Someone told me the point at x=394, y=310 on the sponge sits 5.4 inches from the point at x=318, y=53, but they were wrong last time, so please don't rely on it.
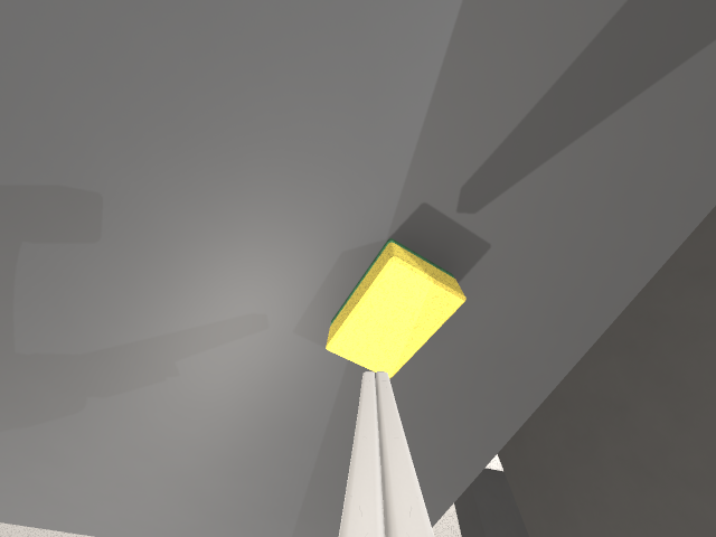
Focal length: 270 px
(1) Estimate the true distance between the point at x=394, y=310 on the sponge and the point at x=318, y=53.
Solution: approx. 5.7 inches
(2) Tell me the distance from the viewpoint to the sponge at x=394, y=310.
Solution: approx. 6.7 inches
